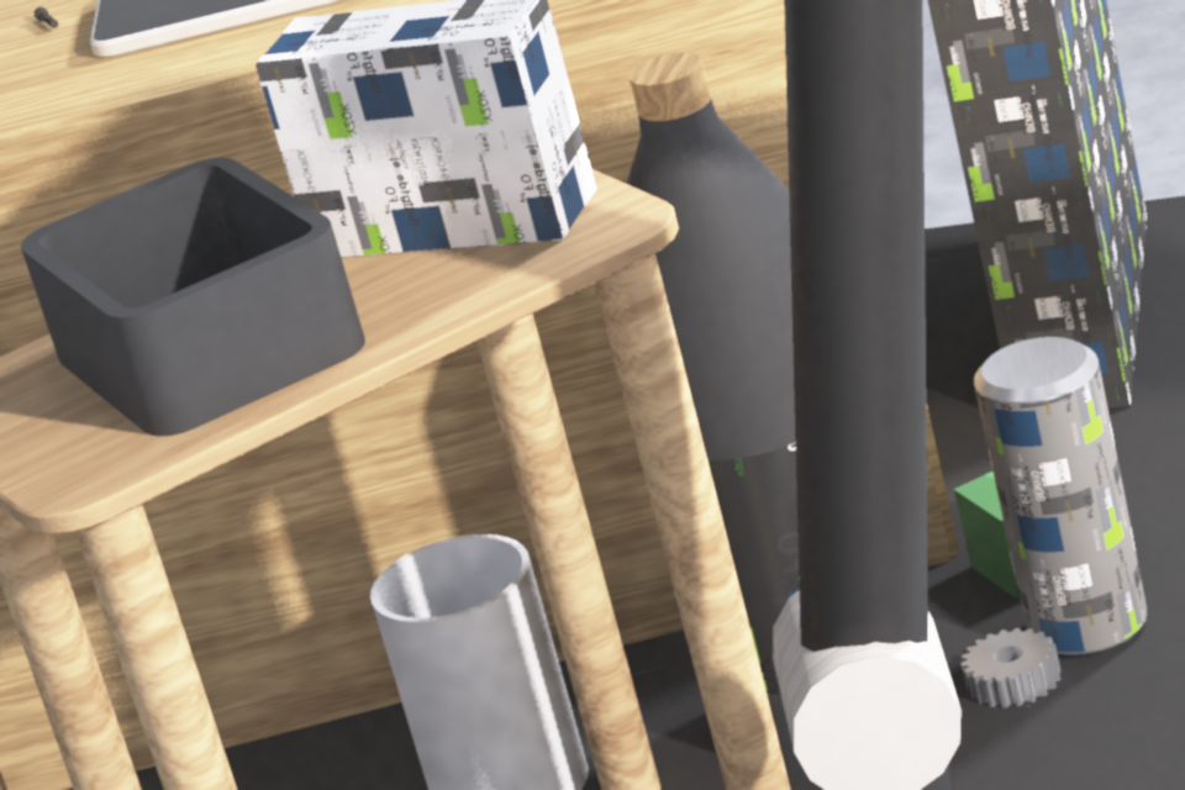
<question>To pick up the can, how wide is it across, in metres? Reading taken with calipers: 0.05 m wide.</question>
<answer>0.05 m</answer>
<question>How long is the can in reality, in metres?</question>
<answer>0.14 m</answer>
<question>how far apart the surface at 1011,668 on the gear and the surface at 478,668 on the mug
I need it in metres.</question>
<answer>0.22 m</answer>
